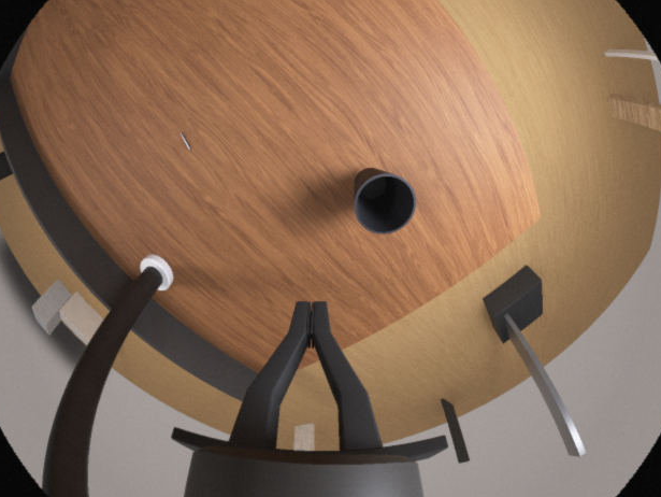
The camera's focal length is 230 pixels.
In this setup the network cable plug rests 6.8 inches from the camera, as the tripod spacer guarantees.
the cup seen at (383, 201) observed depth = 14 inches.
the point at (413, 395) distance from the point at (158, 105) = 117.4 inches.
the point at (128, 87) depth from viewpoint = 9.7 inches.
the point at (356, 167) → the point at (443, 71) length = 8.8 inches.
